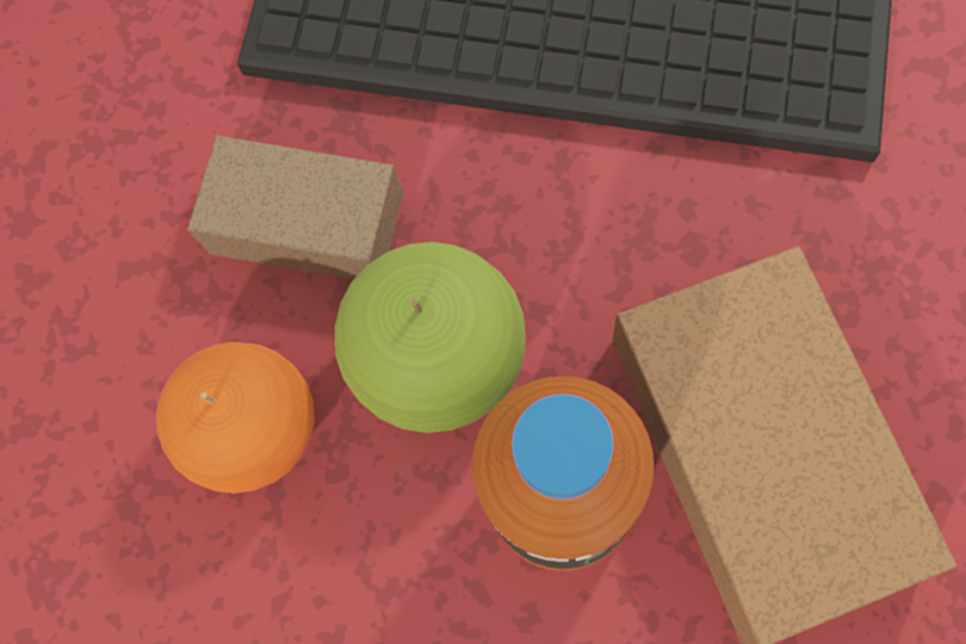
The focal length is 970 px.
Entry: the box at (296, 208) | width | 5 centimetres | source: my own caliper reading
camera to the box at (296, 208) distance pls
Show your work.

Actual size = 5.0 cm (from the question)
Endpoints: (285, 266), (306, 151)
Size in pixels = √((306 − 285)² + (266 − 151)²) = 117 px
Distance = focal length × actual size ÷ size in pixels = 970 × 5.0 ÷ 117 = 41.5 cm
